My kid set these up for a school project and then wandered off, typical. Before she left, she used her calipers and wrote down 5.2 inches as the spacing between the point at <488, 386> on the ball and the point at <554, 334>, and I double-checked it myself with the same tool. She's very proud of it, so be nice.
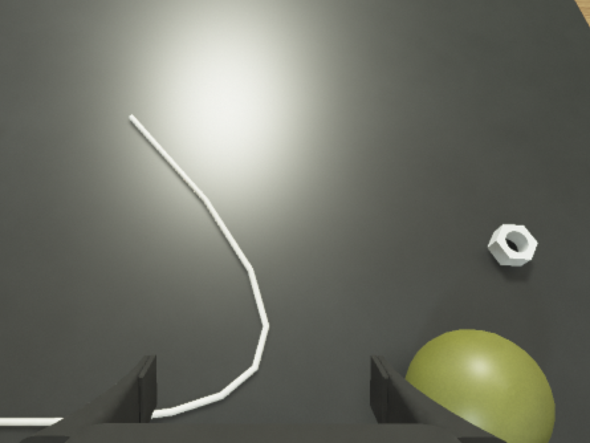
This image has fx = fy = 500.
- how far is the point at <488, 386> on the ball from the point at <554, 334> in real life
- 5.2 inches
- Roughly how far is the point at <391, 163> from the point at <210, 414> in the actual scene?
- 9.2 inches
